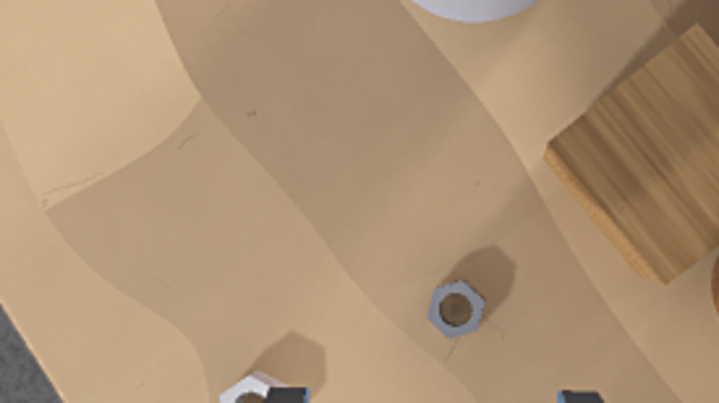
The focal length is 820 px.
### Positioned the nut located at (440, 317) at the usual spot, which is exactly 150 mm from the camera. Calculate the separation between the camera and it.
150 mm.

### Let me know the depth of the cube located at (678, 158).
About 122 mm.

